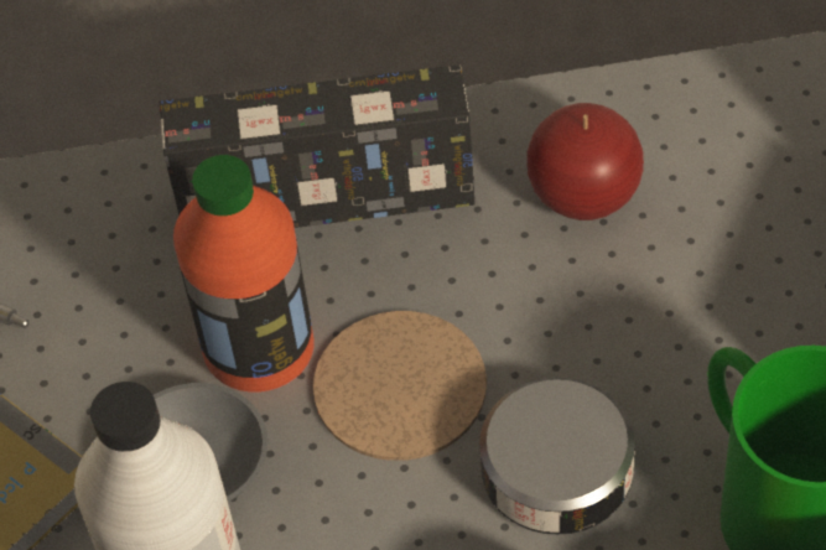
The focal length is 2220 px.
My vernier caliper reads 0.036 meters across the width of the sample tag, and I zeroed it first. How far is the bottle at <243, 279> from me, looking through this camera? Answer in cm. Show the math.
Real size ≈ 6.2 cm
Edges: (186, 287), (299, 258)
Size in the image = √((299 − 186)² + (287 − 258)²) = 117 px
Distance from the camera = focal length × real size / size in the image = 2220 × 6.2 / 117 = 117.6 cm
